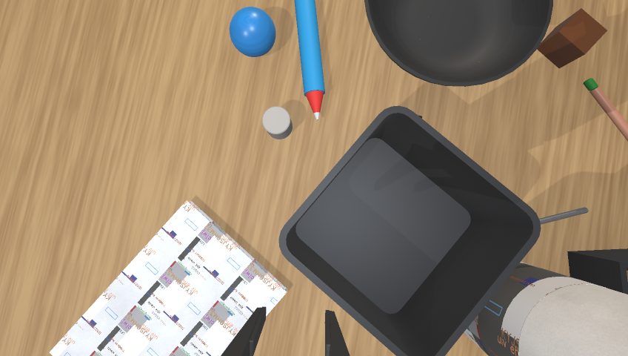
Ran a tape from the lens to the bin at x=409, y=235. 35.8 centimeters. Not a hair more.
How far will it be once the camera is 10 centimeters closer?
25.8 centimeters.
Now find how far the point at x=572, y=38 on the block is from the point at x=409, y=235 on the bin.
About 27.5 centimeters.
